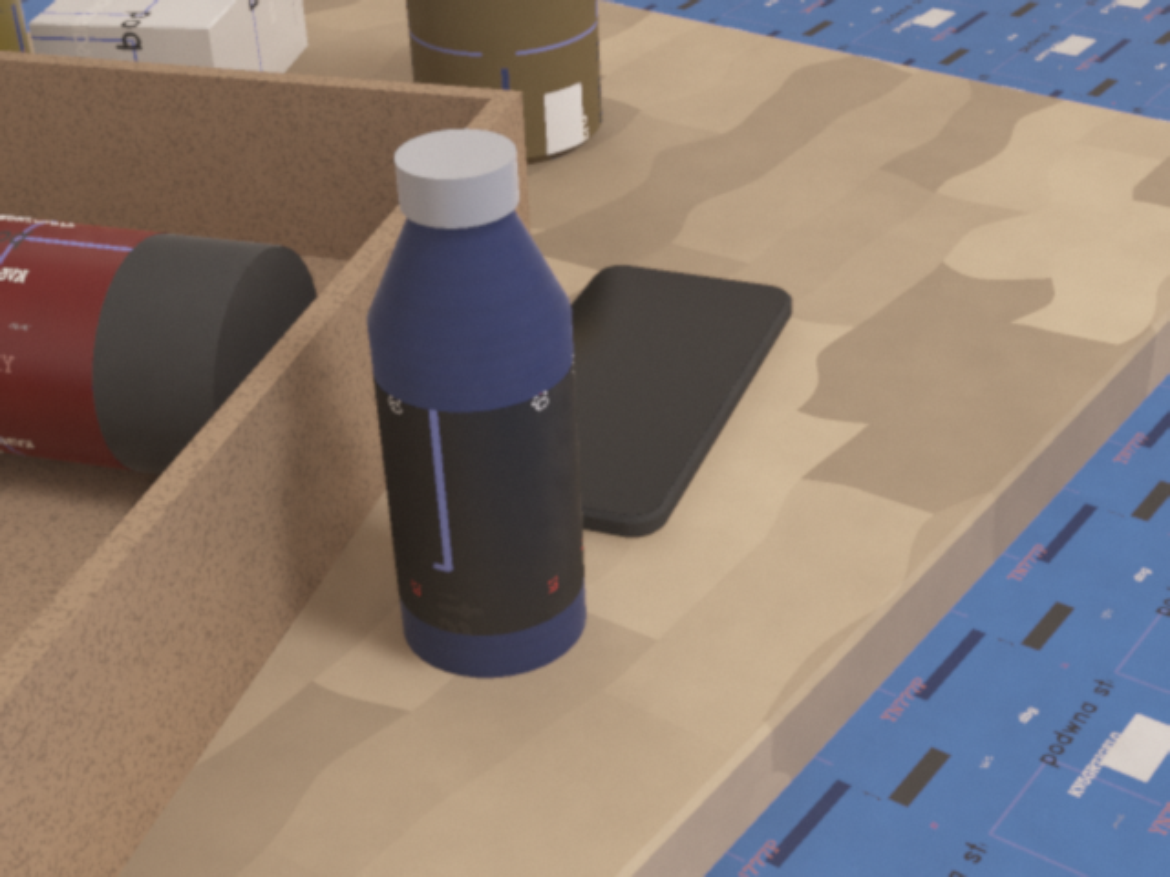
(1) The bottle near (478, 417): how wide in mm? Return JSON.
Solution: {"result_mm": 51}
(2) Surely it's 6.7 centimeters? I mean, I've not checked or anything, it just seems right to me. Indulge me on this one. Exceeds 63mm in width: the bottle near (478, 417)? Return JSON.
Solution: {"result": false}
